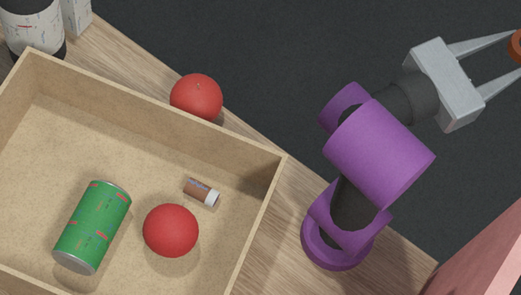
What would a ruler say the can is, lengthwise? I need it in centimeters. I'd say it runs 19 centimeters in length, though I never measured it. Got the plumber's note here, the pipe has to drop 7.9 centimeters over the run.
around 13.1 cm

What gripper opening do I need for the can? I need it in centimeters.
around 6.4 cm

